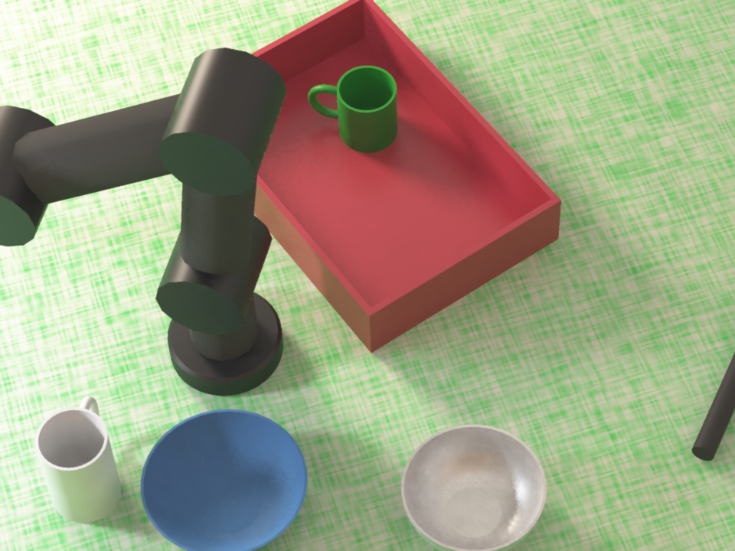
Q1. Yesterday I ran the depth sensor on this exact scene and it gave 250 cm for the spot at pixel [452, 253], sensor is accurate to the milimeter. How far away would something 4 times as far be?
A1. 1000 cm.

